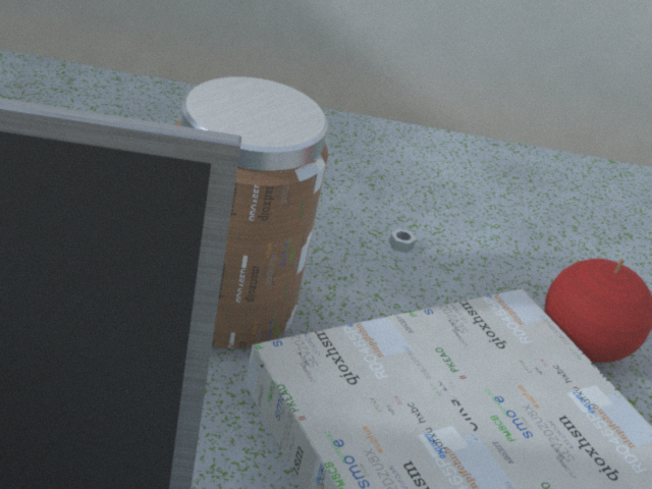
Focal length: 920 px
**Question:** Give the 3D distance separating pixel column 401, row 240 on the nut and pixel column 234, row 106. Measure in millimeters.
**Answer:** 204 millimetres

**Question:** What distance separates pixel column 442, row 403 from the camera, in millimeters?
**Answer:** 493 millimetres

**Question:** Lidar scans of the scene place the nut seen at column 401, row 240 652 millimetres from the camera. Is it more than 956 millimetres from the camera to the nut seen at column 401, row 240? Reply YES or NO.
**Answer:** NO

